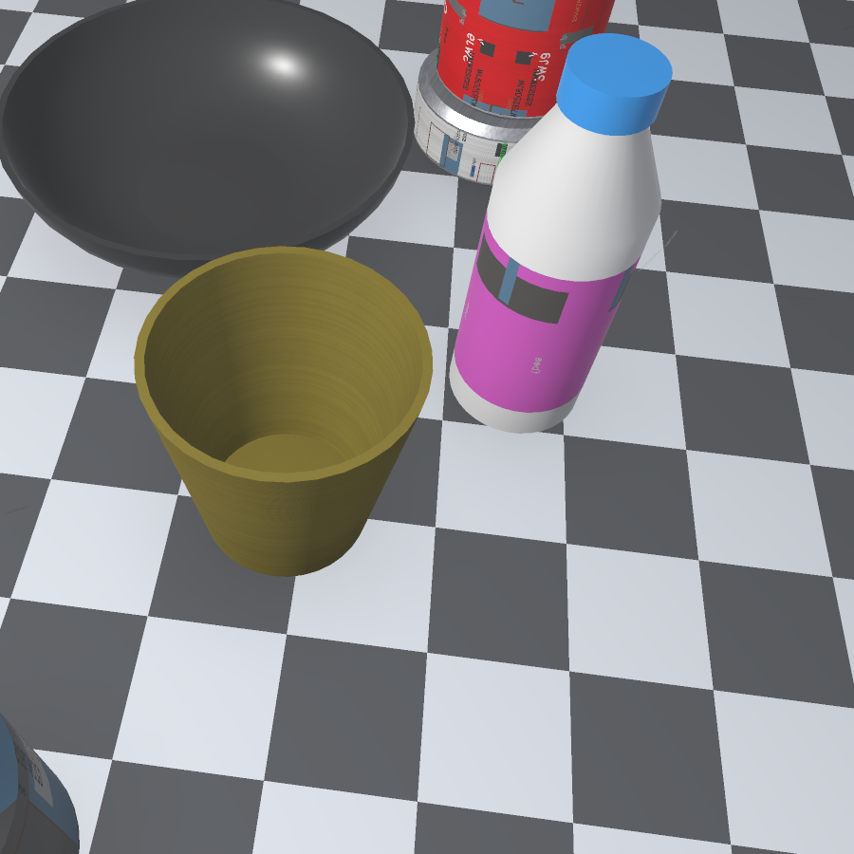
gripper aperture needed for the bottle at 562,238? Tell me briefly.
Width-wise, the bottle at 562,238 comes in at 52 mm.
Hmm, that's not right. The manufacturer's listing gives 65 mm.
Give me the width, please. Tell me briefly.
Width-wise, the bottle at 562,238 comes in at 65 mm.
